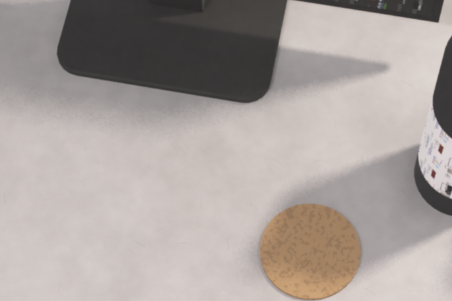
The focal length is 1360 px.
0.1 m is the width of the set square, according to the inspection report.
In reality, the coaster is 0.09 m wide.
